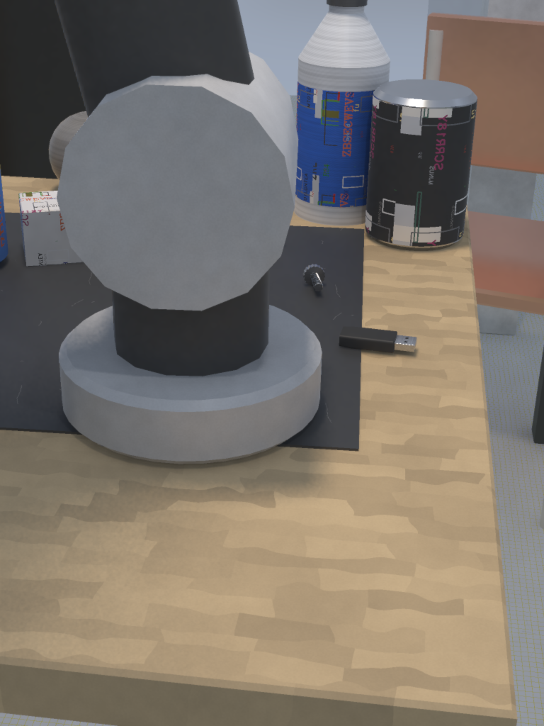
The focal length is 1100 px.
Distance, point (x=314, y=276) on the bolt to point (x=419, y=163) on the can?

121 mm

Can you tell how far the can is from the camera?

769 mm

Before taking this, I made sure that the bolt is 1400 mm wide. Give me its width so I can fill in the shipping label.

About 14 mm, going by the photo. Is 1400 mm a typo?

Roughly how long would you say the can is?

125 mm

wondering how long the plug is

45 mm

